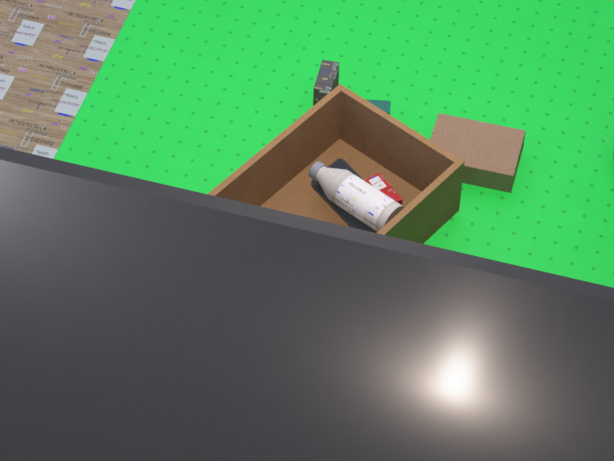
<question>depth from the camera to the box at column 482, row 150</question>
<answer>9.6 feet</answer>
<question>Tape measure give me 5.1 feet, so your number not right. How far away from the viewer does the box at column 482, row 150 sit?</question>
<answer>5.1 feet</answer>
